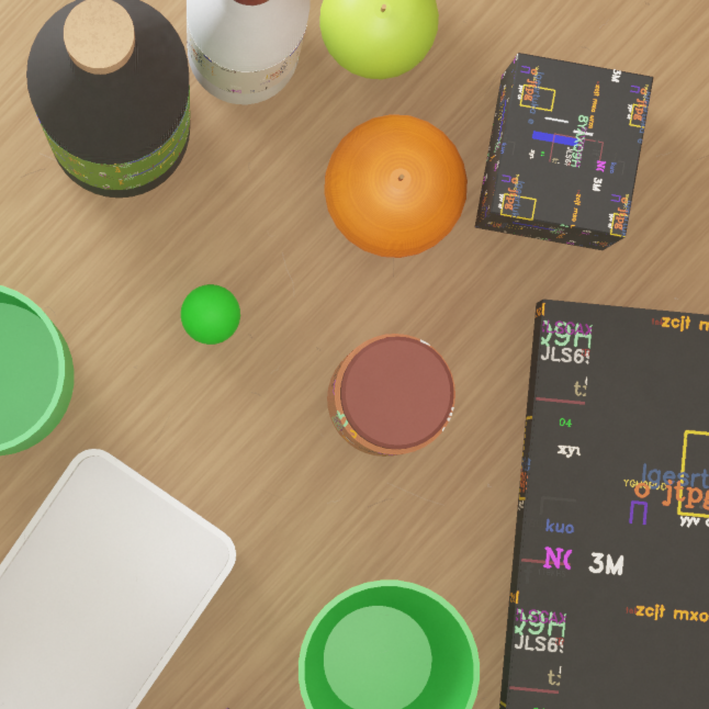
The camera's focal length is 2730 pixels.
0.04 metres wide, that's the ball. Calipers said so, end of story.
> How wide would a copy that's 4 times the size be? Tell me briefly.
That comes to 0.16 metres.
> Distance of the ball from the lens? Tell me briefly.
Relative to the camera, the ball sits at a depth of 1.87 metres.
